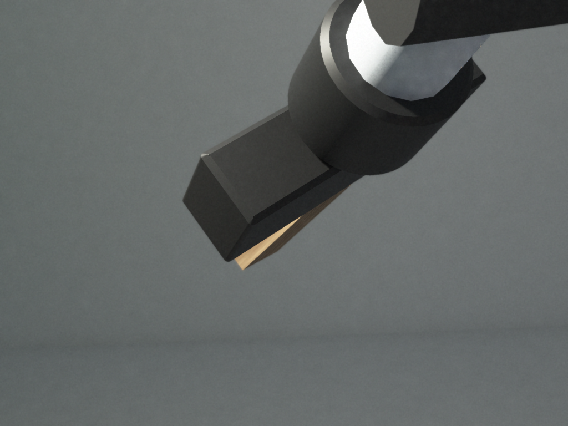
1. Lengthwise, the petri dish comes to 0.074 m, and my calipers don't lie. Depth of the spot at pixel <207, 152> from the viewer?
0.386 m
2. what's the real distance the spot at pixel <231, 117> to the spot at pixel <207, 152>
2.78 m
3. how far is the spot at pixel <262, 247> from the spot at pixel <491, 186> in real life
2.646 m
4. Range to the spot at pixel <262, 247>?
0.525 m
